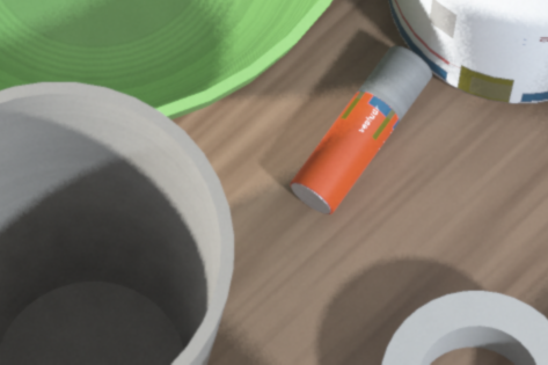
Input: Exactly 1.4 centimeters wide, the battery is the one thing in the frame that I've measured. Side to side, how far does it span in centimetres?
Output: 1.4 cm
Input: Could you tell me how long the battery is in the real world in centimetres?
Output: around 5.1 cm
